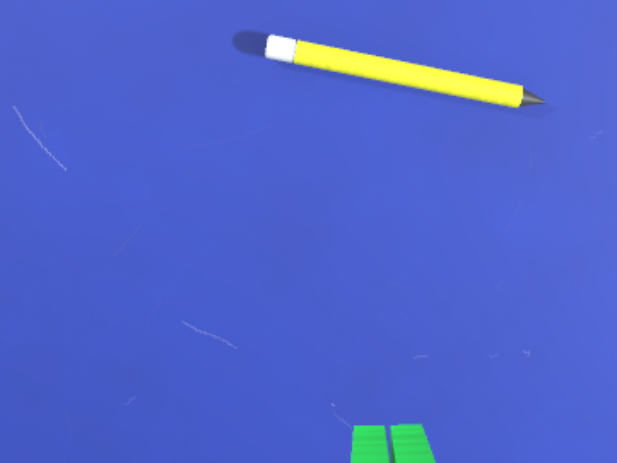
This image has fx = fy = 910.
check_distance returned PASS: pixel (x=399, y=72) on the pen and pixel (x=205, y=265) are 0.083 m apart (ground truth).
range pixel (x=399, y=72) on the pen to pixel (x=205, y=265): 0.083 m.
